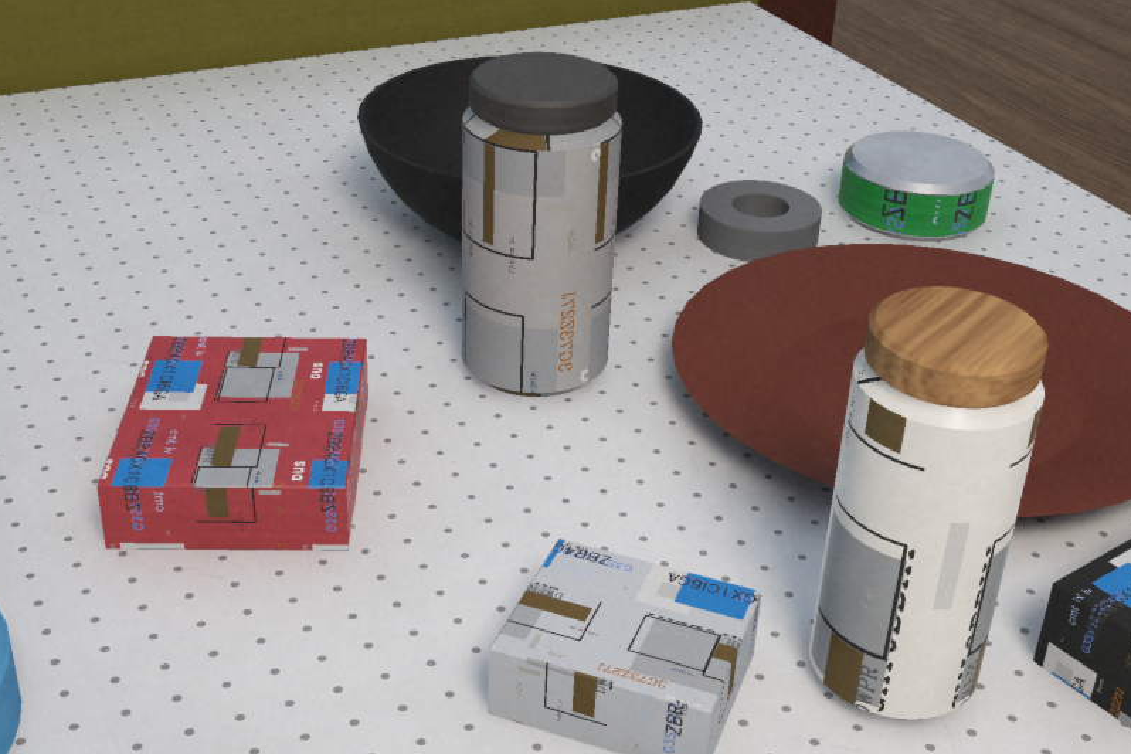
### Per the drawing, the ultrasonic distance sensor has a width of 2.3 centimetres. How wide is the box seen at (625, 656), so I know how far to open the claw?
8.2 centimetres.

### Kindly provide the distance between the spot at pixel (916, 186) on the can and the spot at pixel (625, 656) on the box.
42.8 centimetres.

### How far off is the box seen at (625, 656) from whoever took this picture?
52.3 centimetres.

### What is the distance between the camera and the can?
85.5 centimetres.

